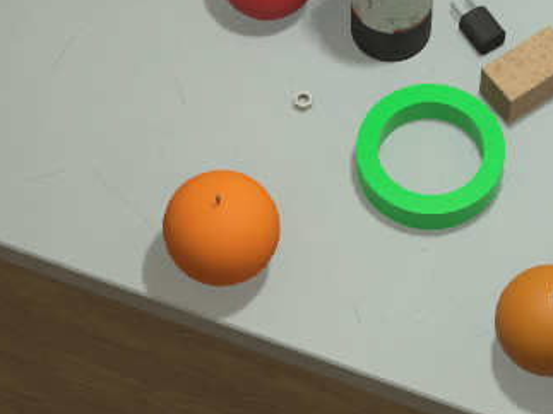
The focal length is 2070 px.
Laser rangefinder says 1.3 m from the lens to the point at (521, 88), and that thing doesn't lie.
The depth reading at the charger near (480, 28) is 1.34 m.
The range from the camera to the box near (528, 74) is 1.3 m.
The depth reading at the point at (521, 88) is 1.3 m.
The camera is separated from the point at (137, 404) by 1.97 m.
